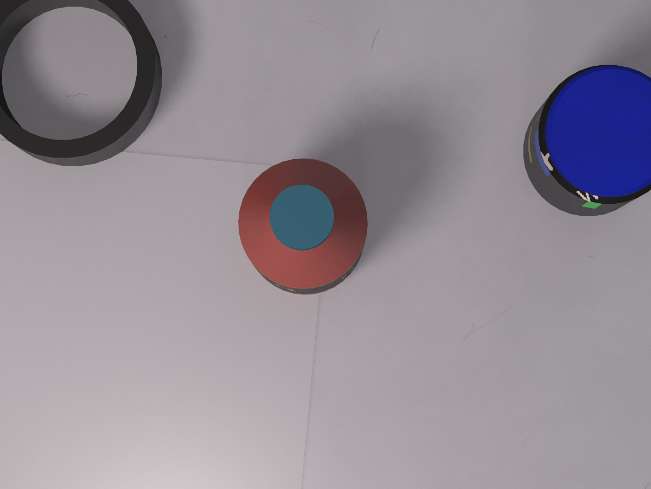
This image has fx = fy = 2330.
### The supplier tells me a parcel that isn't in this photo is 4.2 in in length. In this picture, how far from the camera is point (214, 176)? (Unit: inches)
48.6

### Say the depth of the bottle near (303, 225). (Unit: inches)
42.7

